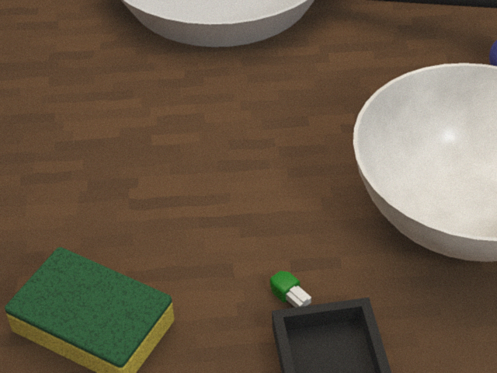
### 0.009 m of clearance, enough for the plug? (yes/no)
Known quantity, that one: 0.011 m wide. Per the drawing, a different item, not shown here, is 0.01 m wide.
no

